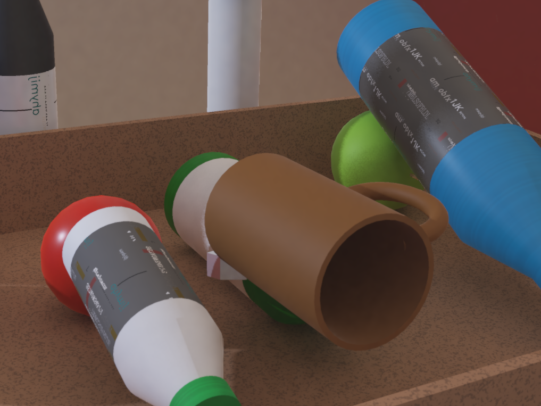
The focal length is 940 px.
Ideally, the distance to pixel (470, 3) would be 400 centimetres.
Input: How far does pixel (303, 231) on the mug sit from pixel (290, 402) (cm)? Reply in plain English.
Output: In the real scene, pixel (303, 231) on the mug and pixel (290, 402) are separated by 11.1 centimetres, point to point.
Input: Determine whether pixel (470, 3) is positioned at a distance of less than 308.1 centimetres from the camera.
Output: no
